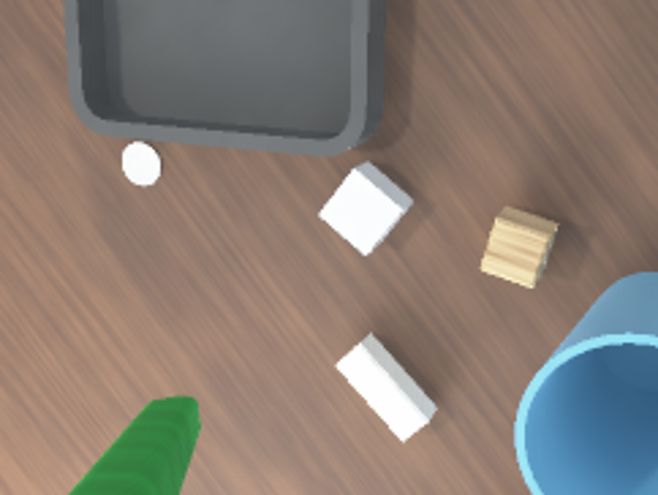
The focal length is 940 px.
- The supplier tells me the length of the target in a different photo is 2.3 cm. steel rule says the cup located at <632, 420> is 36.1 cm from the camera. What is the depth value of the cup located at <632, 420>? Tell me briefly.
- The stated value is 36.1 cm.
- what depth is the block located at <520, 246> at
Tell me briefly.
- 36.6 cm.
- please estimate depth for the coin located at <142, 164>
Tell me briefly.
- Depth: 44.7 cm.
